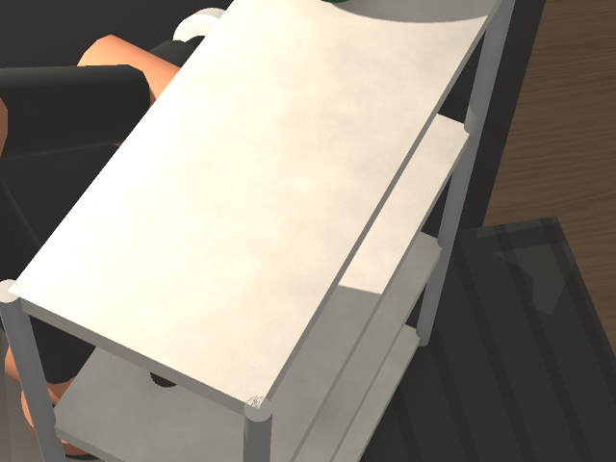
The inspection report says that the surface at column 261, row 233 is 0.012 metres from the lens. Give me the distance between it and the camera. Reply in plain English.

That 0.012 metres doesn't fit this picture. I'd estimate 0.765 metres.

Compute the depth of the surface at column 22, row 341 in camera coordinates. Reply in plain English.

Roughly 0.764 metres from the viewpoint.

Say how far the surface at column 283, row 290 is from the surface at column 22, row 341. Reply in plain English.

Estimated: 0.17 metres.

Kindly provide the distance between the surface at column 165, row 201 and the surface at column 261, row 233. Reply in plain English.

The distance is about 0.066 metres.

